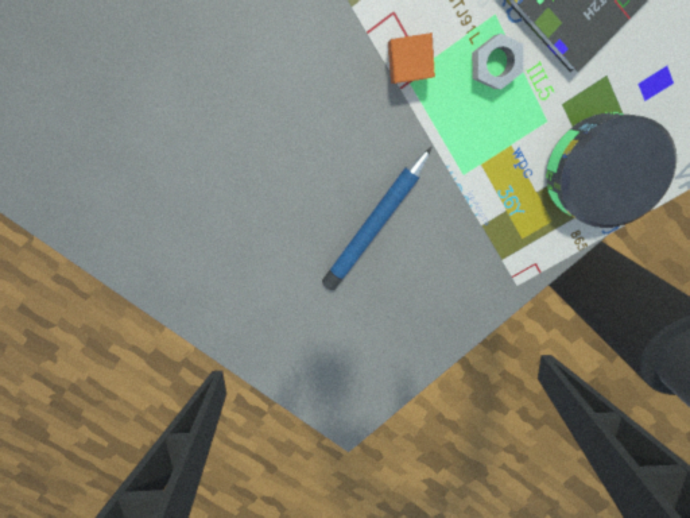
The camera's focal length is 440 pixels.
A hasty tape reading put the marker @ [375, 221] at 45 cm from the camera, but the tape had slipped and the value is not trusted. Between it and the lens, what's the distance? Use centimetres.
about 36.1 cm
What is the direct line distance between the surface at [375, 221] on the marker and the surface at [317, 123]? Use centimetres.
about 9.1 cm
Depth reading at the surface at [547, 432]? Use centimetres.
about 146.5 cm
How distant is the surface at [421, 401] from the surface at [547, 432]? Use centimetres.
about 45.3 cm
